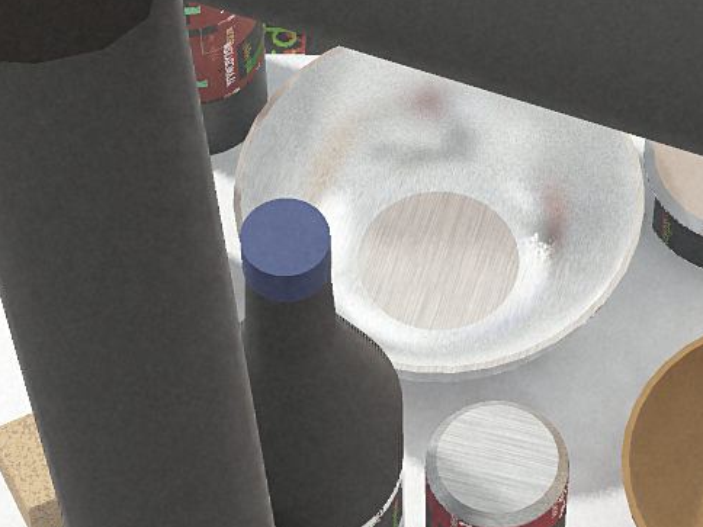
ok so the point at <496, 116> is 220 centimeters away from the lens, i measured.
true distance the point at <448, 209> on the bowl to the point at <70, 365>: 75.5 centimeters.
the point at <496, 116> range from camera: 220 centimeters.
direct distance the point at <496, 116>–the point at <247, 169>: 16 centimeters.
